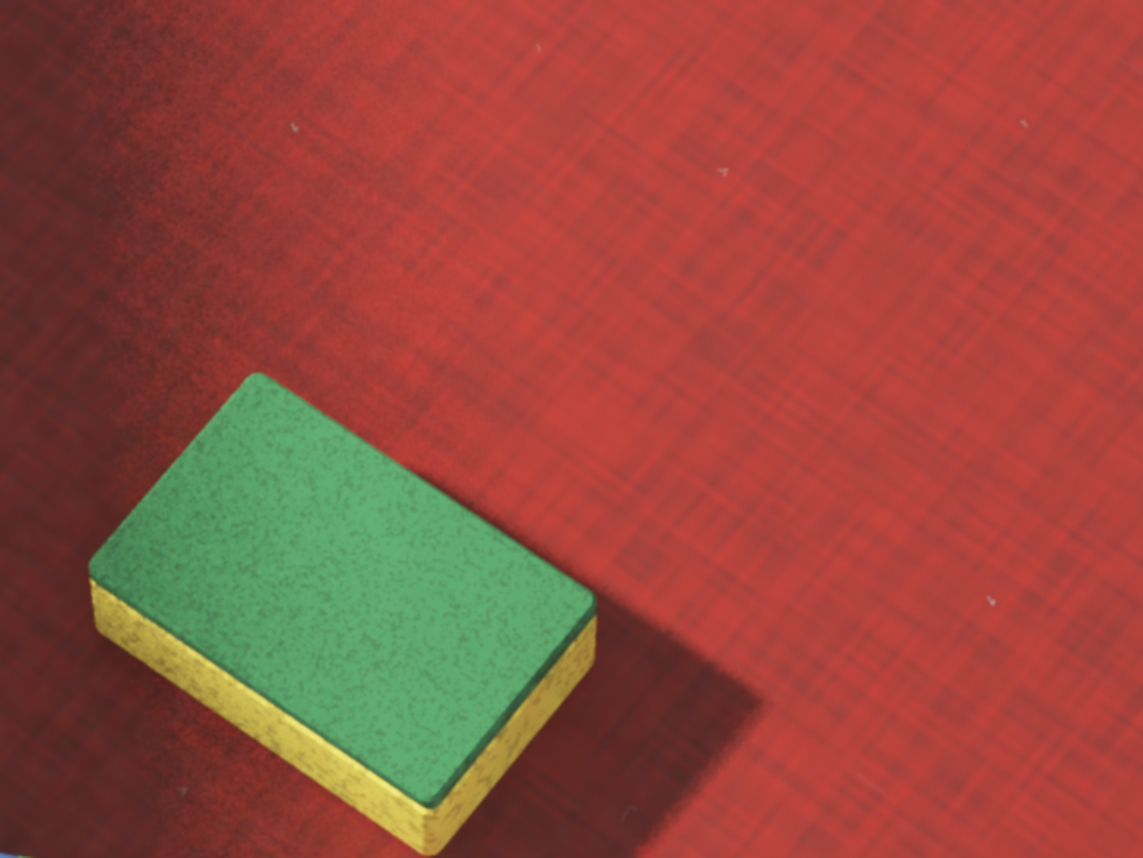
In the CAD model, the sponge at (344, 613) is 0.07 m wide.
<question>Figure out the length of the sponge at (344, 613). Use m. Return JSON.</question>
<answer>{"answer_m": 0.1}</answer>
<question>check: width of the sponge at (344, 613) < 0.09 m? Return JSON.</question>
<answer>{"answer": true}</answer>
